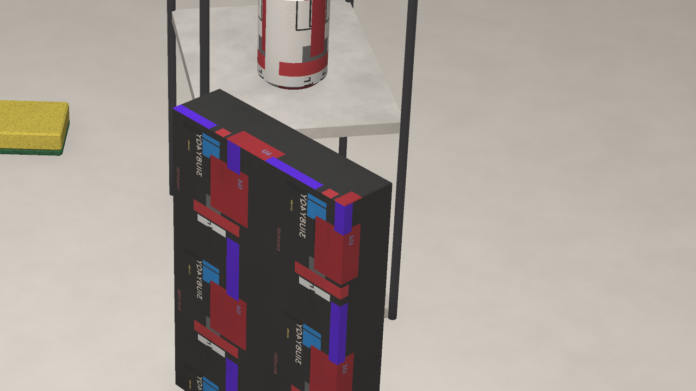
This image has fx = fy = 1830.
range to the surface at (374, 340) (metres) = 1.44
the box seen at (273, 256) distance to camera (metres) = 1.43
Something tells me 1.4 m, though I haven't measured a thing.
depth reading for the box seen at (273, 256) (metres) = 1.43
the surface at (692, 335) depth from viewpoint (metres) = 1.7
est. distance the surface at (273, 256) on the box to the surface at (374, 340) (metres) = 0.1
